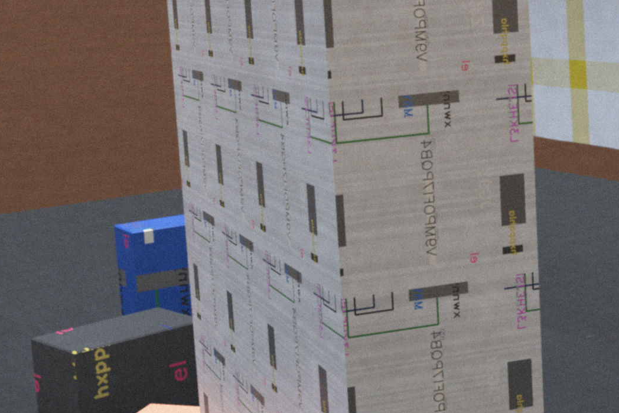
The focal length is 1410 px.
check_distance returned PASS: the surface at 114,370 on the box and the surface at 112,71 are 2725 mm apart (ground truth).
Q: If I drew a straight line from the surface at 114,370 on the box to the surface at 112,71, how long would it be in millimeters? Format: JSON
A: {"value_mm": 2725}
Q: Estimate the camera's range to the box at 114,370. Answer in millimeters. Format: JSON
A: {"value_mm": 622}
